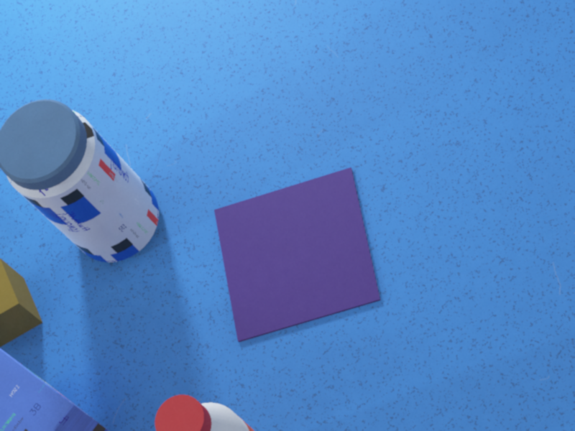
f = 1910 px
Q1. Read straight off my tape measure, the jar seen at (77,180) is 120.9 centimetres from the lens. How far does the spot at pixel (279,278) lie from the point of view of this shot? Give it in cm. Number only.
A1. 127

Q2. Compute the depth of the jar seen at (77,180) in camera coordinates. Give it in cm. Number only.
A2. 120.9

